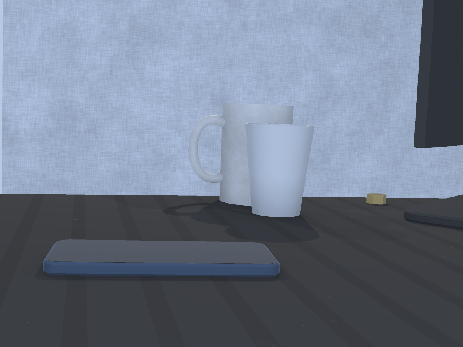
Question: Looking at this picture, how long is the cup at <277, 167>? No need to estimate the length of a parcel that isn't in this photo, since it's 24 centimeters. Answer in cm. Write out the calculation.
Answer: Depth: about 65.5 cm
Endpoints: (276, 216), (279, 124)
Apparent span = sqrt((279 - 276)^2 + (216 - 124)^2) = 92 px
Focal length: about 700 px
Actual span = depth * apparent span / focal length = 65.5 * 92 / 700 = 8.6 cm
